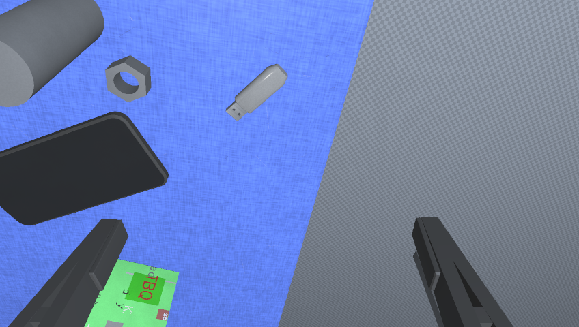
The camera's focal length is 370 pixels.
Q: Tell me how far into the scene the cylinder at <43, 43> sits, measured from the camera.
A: 18 cm
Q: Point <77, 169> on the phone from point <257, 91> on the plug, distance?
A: 16.5 cm
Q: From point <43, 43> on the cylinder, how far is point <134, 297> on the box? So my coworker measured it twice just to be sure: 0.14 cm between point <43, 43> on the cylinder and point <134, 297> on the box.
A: I think there's been a mix-up: it looks like 26.2 cm, not 0.14 cm.
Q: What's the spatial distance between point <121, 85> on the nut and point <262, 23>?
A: 10.8 cm
